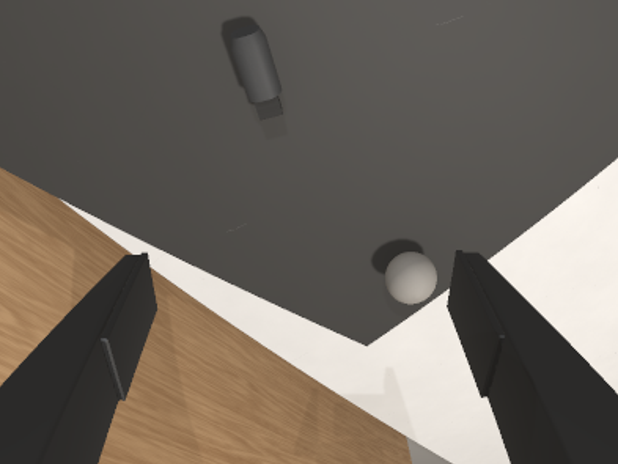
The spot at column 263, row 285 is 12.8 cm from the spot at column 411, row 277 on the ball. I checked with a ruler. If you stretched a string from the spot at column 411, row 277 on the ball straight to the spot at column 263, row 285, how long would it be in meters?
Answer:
0.128m
